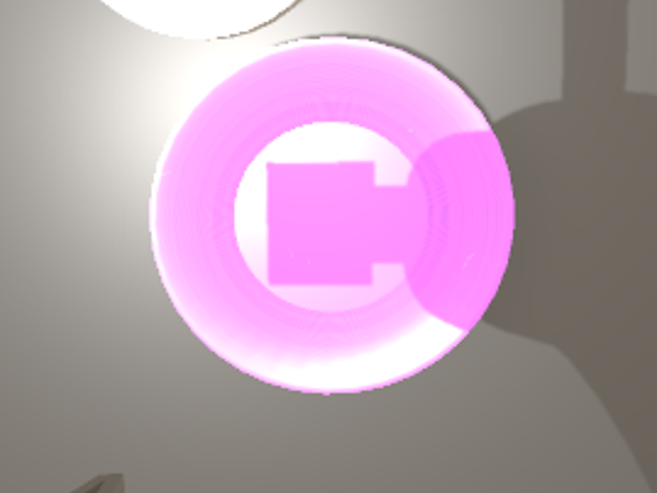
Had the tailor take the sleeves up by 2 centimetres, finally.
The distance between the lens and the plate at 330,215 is 30.1 centimetres.
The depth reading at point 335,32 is 28.7 centimetres.
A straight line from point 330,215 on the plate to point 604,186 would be 11.1 centimetres long.
